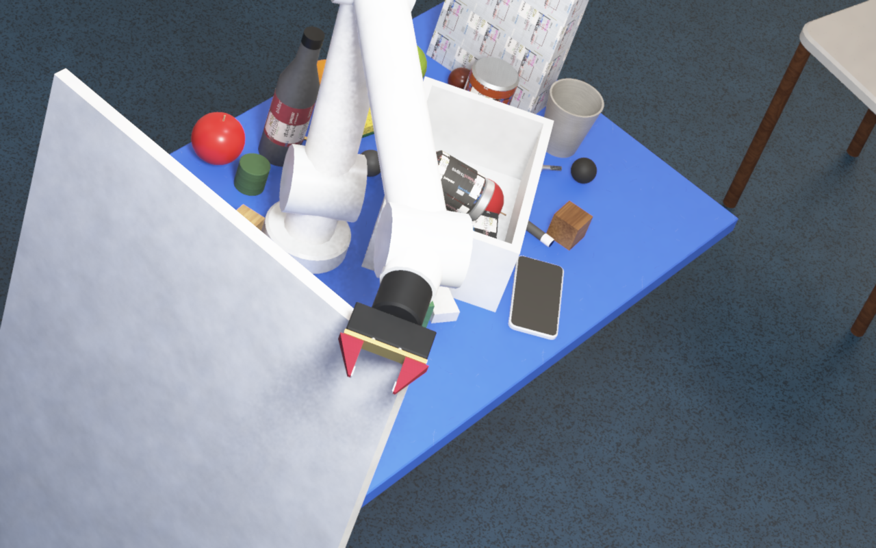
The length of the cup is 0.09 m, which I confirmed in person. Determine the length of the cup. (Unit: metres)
It's 0.09 m long.
